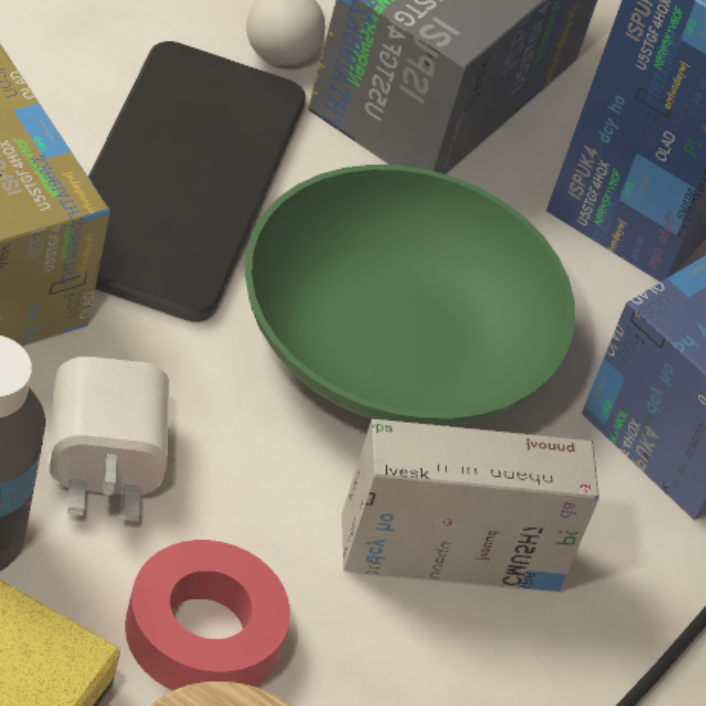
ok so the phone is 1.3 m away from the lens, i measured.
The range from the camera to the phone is 1.3 m.
